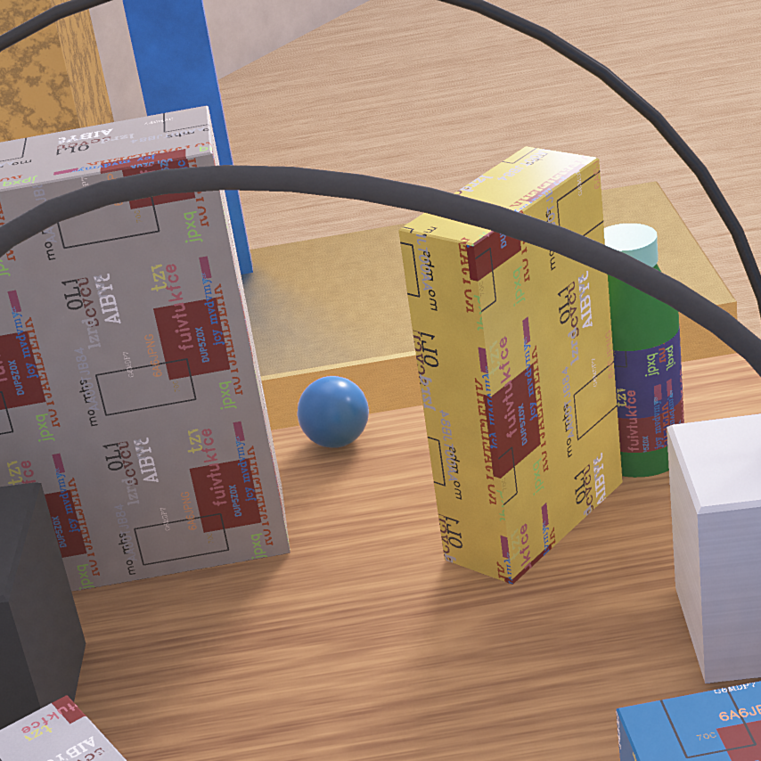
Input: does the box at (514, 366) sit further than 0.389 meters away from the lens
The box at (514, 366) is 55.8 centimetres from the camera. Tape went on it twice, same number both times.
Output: Yes.
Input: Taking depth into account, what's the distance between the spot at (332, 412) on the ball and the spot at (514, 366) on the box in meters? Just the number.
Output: 0.13
